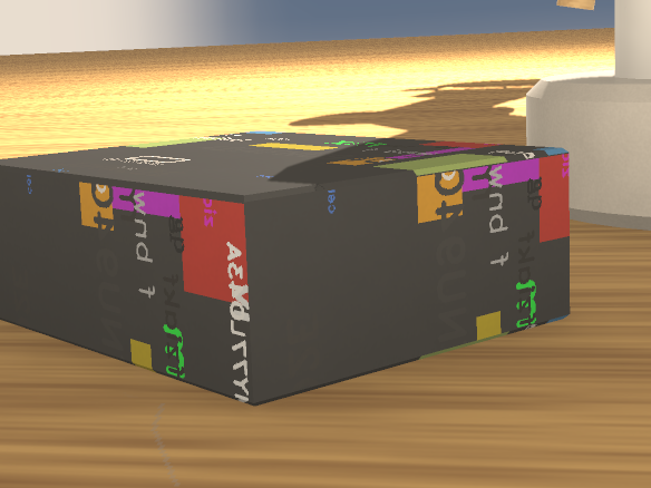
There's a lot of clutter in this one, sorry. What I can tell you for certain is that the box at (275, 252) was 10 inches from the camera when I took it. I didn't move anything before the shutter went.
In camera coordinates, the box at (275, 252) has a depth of 10 inches.
